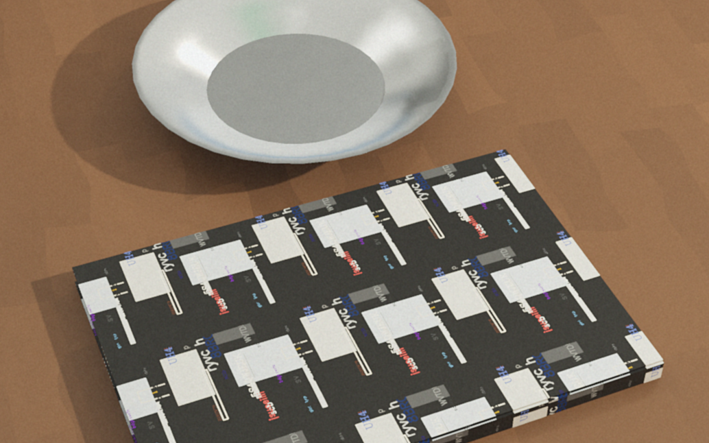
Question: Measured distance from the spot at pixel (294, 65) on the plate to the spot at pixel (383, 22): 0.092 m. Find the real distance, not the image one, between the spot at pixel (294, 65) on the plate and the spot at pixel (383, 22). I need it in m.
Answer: I get 0.092 metres.

